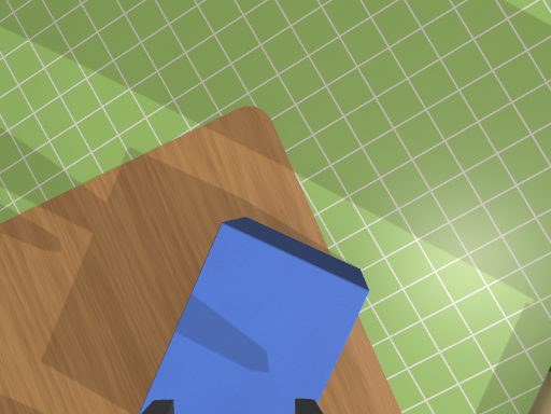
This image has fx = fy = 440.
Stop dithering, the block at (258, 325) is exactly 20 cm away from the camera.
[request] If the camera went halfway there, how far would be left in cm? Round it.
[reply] 10 cm
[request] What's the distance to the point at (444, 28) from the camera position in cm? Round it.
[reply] 25 cm
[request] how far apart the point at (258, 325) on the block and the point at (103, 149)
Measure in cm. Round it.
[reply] 15 cm
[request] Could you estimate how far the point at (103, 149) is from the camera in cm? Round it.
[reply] 27 cm
